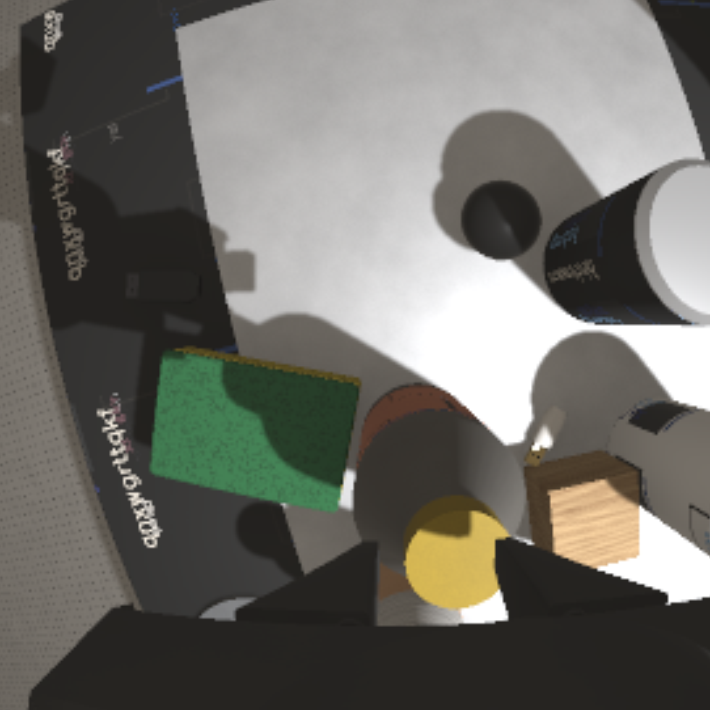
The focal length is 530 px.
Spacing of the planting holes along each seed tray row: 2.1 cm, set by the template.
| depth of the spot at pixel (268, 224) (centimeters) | 29 |
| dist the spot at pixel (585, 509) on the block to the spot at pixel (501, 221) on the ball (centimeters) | 15 |
